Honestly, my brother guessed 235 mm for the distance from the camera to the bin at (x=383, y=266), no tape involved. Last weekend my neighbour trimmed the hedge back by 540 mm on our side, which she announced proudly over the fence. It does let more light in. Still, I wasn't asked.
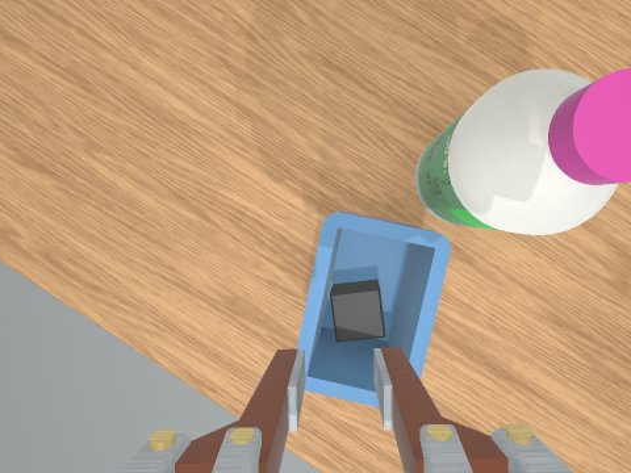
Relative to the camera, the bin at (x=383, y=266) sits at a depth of 260 mm.
